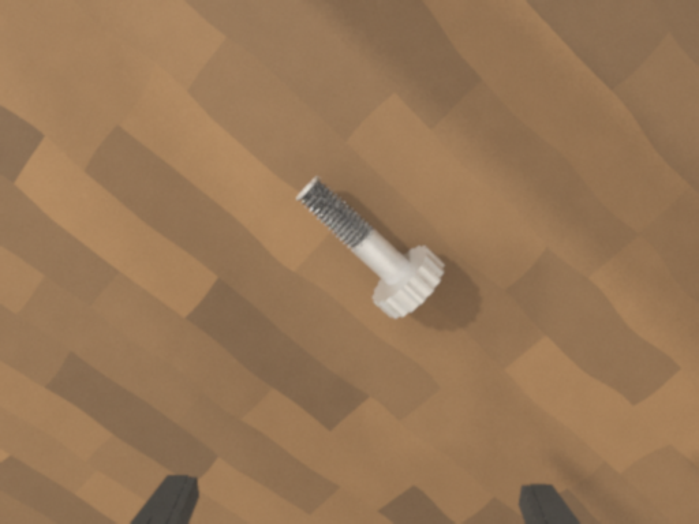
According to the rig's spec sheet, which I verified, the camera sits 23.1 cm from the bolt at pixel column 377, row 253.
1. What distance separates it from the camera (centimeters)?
23.1 cm.
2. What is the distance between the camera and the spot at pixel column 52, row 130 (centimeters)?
24.4 cm.
